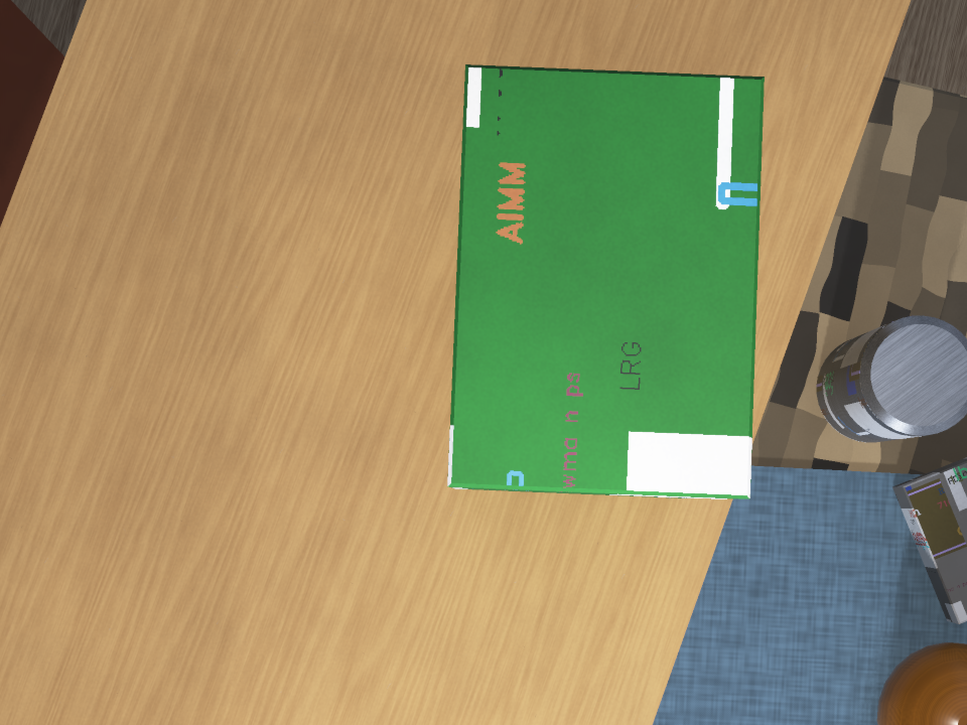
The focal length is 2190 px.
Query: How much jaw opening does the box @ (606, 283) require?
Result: 6.5 centimeters
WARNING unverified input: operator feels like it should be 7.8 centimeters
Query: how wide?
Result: 6.5 centimeters
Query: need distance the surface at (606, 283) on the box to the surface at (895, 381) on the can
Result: 51.3 centimeters
